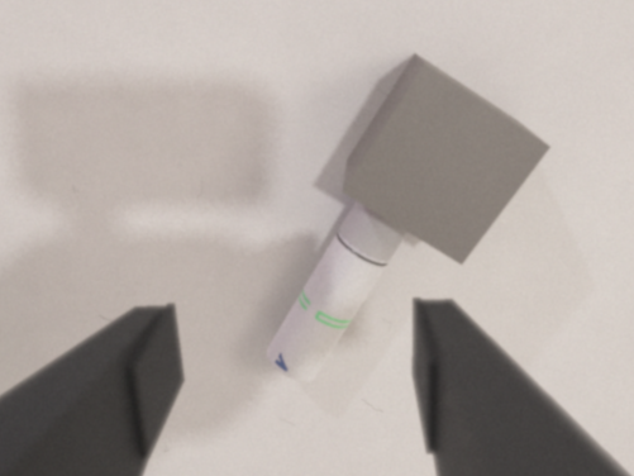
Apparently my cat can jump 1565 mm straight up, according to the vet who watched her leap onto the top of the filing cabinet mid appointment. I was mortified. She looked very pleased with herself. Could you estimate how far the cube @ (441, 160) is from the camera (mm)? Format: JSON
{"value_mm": 163}
